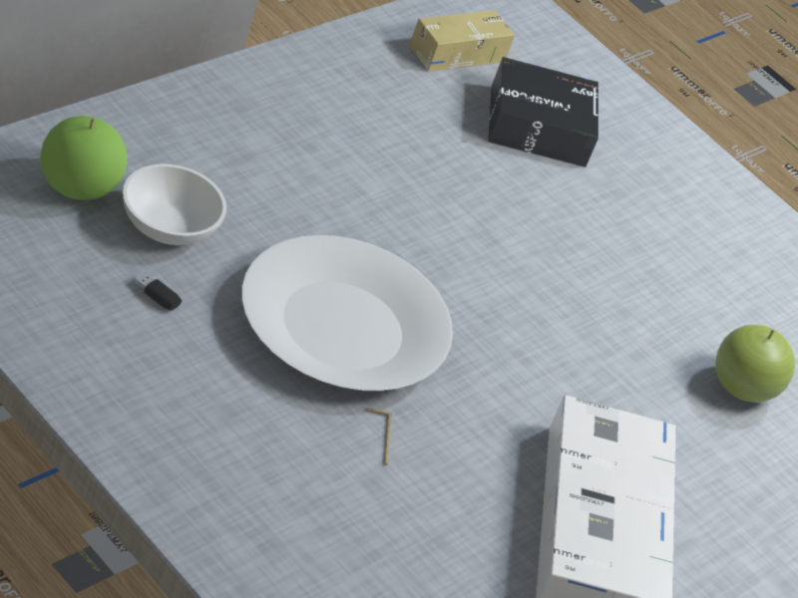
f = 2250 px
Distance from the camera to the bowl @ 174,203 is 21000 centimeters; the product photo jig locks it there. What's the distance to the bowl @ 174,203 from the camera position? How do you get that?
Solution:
21000 centimeters can't be right, so I'll go by the picture.
True span ≈ 8.6 cm
Opposite edges: (124, 204), (225, 204)
Apparent span = 225 − 124 = 101 px
Depth = focal length × true span ÷ apparent span = 2250 × 8.6 ÷ 101 = 191.6 cm
